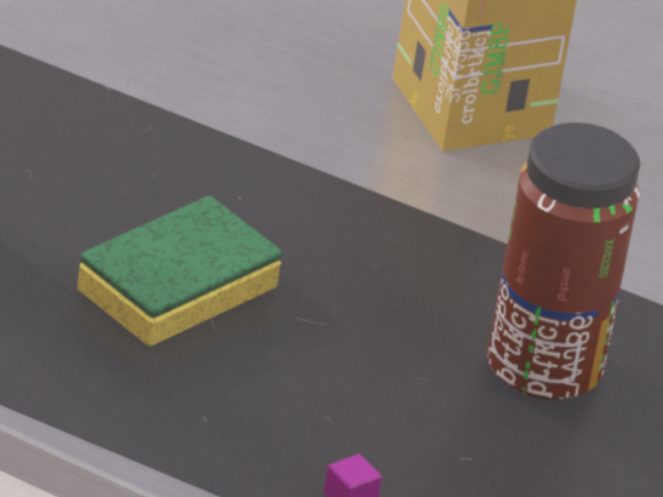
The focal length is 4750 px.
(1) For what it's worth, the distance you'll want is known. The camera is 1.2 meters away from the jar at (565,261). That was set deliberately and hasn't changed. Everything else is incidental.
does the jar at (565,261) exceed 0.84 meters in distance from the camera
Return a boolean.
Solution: true
